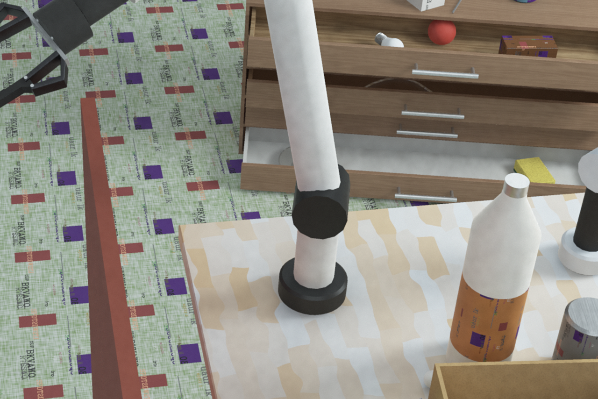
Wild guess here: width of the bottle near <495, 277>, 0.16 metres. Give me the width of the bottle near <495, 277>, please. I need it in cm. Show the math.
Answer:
Distance ≈ 166.1 cm
Edge pixels: (464, 264), (531, 277)
Size in the image = √((531 − 464)² + (277 − 264)²) = 68 px
Focal length ≈ 1310 px
Physical size = distance × size in the image ÷ focal length = 166.1 × 68 ÷ 1310 = 8.6 cm
